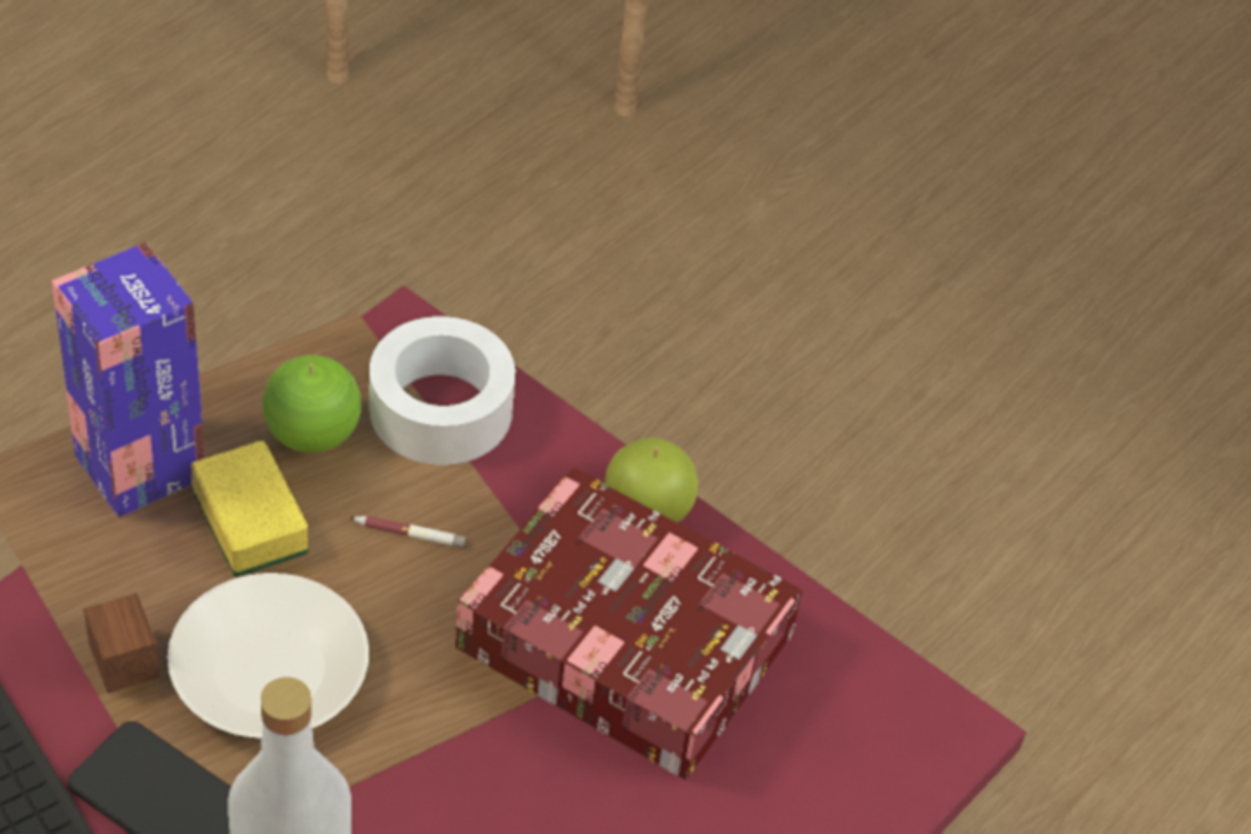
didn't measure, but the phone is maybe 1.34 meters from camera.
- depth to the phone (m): 1.74
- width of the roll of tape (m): 0.11
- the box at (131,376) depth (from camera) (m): 1.8
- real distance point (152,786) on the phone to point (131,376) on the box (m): 0.3
